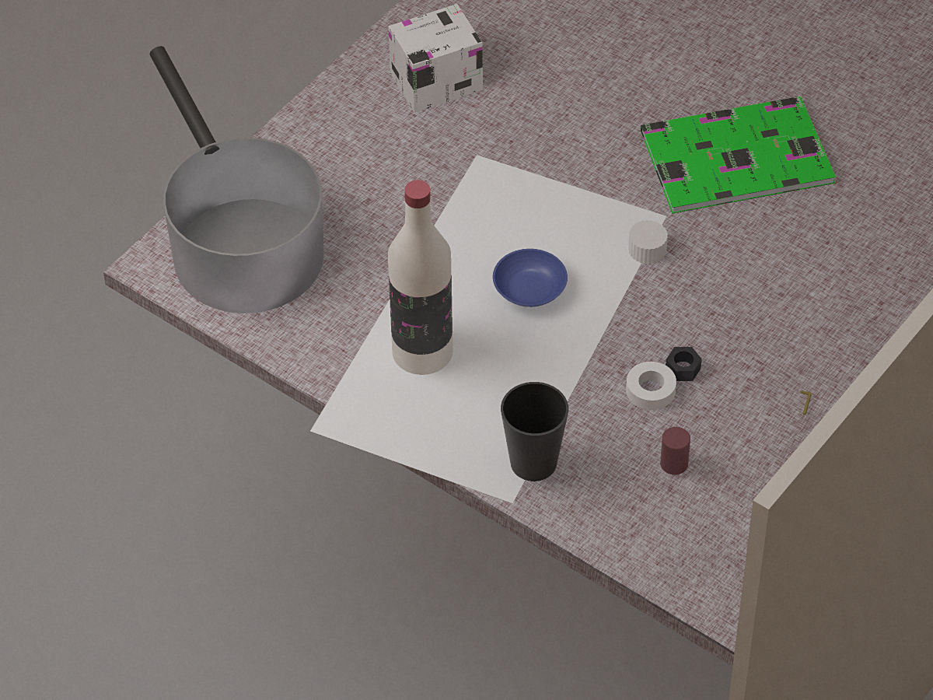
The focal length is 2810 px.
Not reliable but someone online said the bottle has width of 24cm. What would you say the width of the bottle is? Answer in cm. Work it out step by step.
Distance: about 337.8 cm
Endpoints: (388, 278), (450, 276)
Apparent size = sqrt((450 - 388)^2 + (278 - 276)^2) = 62 px
Actual size = distance * apparent size / focal length = 337.8 * 62 / 2810 = 7.5 cm
